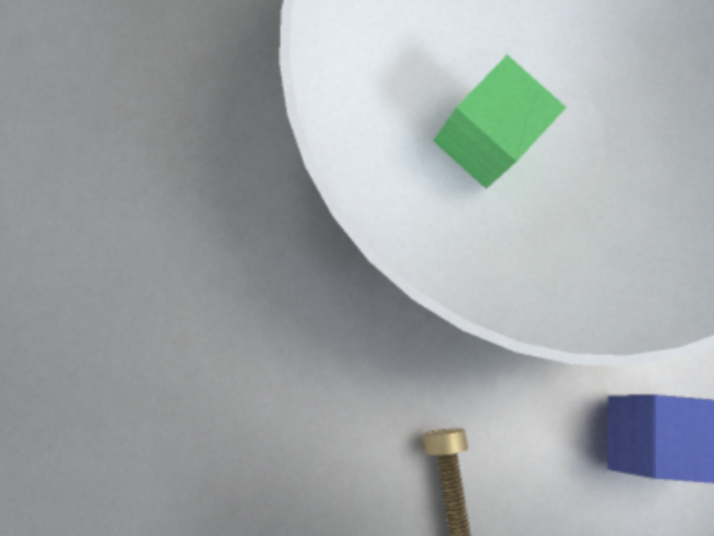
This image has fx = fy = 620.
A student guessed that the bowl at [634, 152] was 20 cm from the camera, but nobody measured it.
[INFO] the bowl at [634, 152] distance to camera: 26.1 cm
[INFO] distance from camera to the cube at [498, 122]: 22.4 cm
